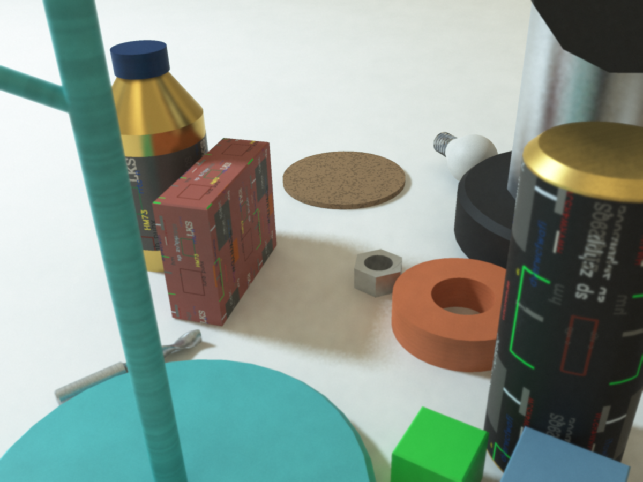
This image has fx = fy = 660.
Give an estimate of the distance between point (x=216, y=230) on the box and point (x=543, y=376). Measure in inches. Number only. 6.7
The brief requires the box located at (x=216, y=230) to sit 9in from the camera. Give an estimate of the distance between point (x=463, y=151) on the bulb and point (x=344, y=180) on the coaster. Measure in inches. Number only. 3.4
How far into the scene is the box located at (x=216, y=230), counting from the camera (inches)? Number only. 12.8
